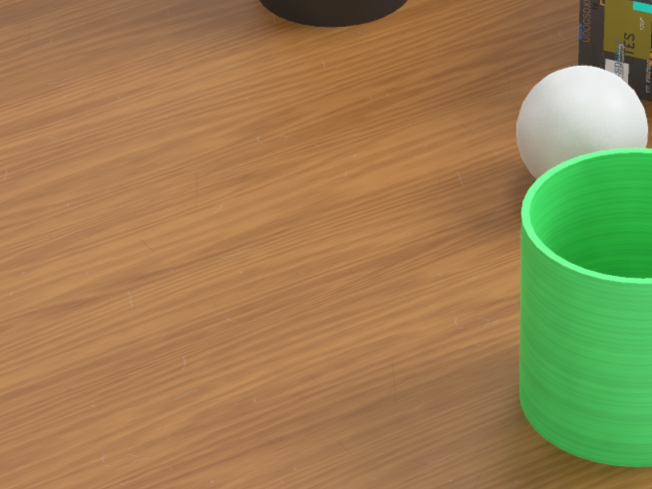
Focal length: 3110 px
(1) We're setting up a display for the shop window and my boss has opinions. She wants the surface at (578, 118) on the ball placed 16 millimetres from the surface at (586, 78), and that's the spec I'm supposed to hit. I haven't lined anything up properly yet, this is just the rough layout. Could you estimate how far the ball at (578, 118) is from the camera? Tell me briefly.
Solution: It's 1313 millimetres away.
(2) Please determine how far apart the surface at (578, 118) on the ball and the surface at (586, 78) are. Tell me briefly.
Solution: Roughly 20 millimetres.
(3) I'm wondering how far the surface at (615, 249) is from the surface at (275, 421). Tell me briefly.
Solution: I get 153 millimetres.
